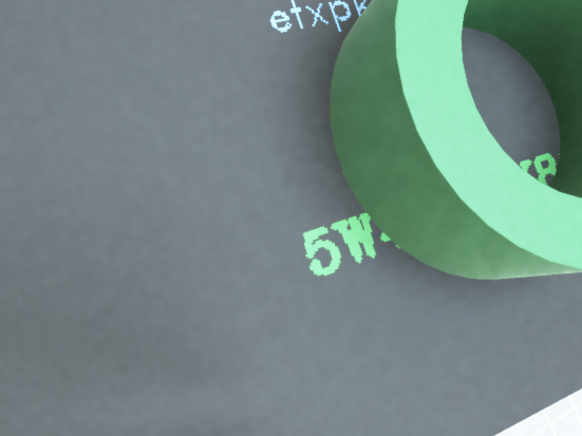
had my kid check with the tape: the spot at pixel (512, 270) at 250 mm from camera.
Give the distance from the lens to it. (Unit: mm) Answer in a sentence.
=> It's 250 mm, as stated.
